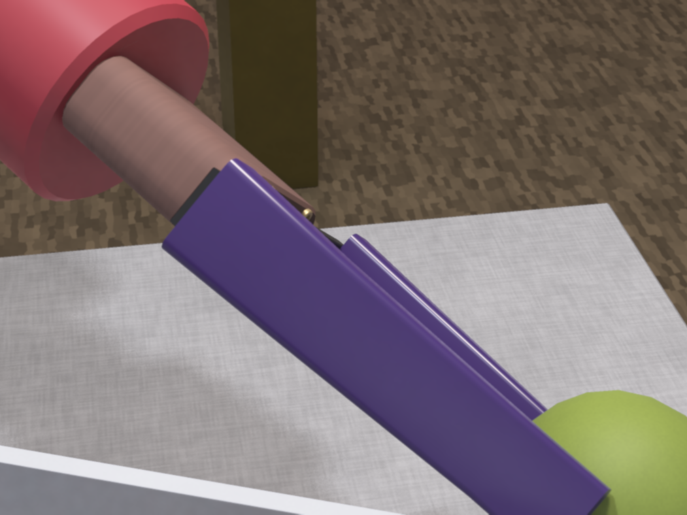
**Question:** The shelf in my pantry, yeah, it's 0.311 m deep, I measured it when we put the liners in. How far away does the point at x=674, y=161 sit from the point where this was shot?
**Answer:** 2.25 m

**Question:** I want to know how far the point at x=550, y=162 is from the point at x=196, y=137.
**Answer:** 1.894 m

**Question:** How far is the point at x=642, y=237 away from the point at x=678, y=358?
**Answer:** 1.444 m

